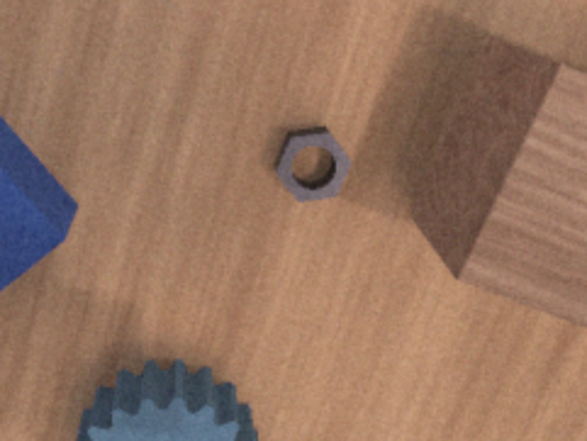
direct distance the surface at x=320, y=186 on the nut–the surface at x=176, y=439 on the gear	3 inches
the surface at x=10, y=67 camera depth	10 inches
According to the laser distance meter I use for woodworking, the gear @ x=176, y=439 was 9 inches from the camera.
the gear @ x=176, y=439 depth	9 inches
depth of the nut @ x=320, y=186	9 inches
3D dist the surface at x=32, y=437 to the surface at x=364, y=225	4 inches
